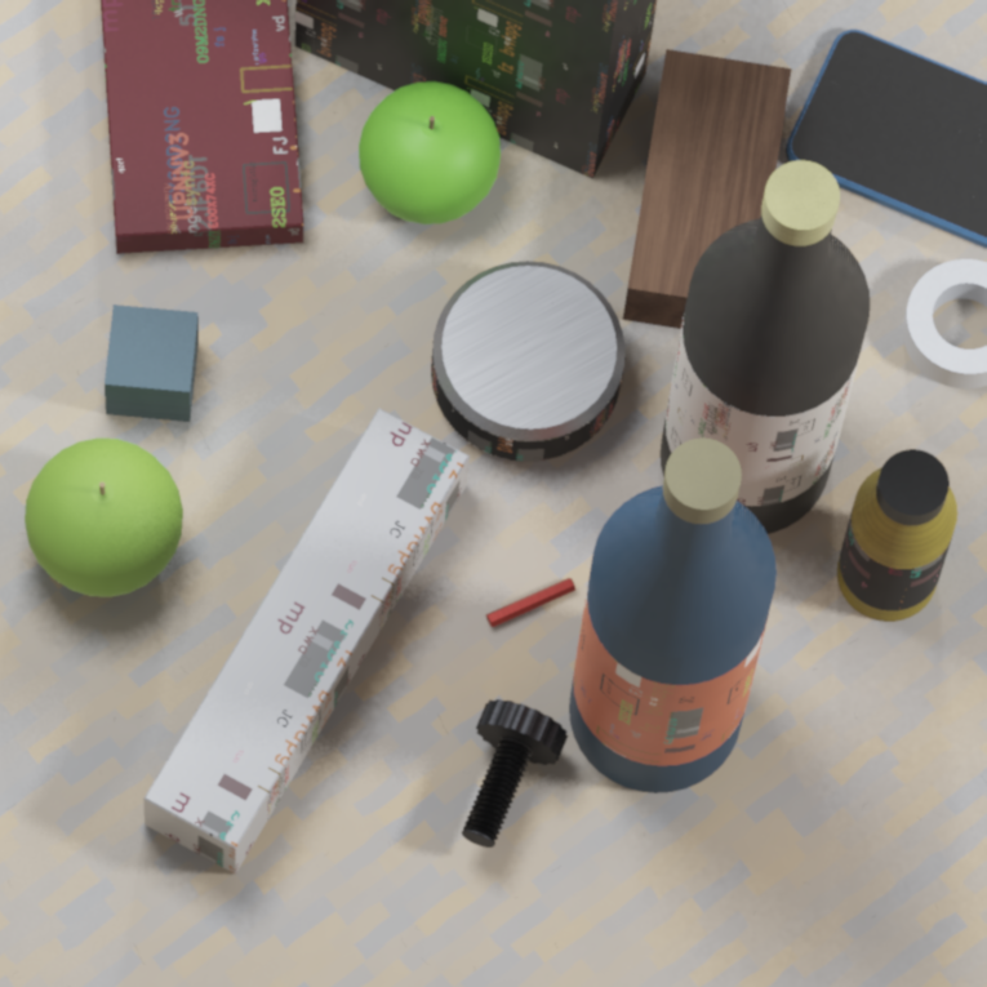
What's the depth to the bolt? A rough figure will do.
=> ~2.8 meters
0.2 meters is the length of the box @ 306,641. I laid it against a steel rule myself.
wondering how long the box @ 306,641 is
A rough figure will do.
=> 0.2 meters
